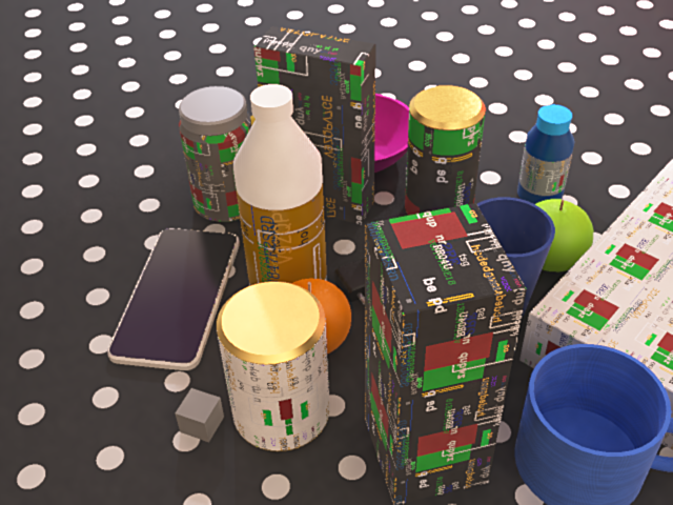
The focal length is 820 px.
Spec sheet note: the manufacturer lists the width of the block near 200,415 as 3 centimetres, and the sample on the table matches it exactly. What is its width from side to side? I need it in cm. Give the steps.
Actual size = 3.0 cm (from the question)
No estimate is needed, so the answer is 3.0 cm.
